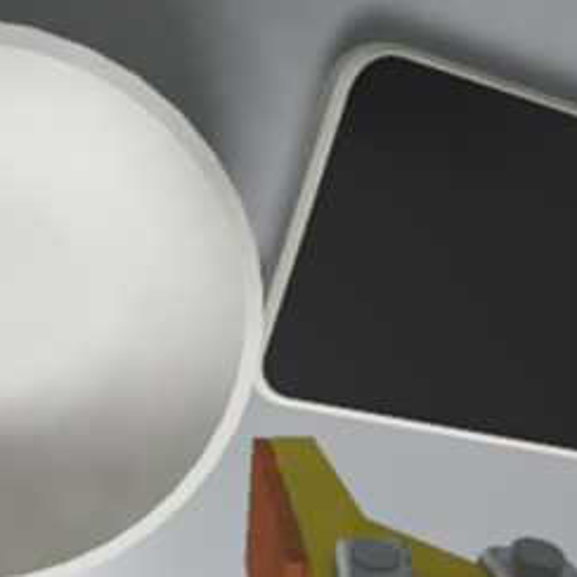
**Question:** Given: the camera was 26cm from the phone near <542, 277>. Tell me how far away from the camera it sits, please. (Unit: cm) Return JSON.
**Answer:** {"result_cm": 26}

